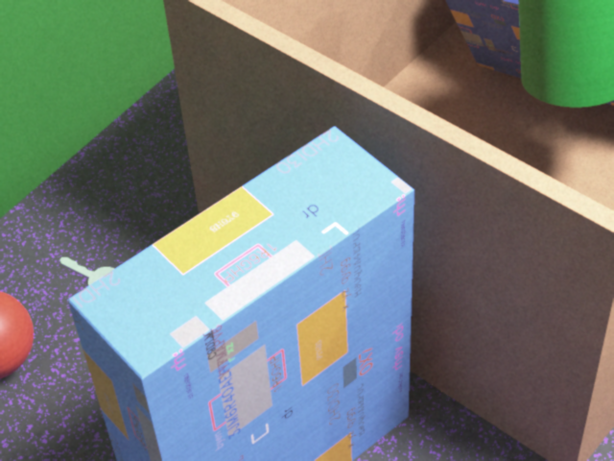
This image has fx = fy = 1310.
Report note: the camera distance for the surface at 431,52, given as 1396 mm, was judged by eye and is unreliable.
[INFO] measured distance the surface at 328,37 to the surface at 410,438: 276 mm
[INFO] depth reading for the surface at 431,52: 1007 mm
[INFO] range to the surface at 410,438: 793 mm
